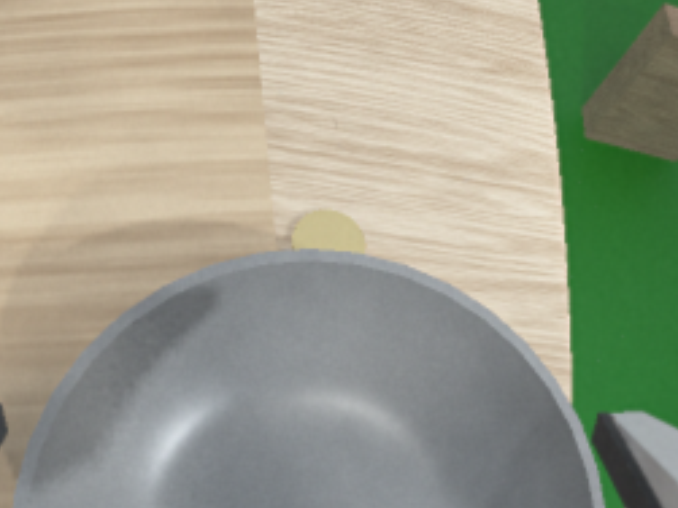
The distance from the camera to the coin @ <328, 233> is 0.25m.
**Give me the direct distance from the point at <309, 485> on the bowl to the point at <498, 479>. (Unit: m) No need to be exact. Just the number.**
0.06

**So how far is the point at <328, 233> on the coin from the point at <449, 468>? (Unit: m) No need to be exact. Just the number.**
0.09

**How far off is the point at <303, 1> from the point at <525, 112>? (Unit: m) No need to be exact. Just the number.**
0.11

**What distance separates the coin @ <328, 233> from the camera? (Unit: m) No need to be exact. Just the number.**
0.25

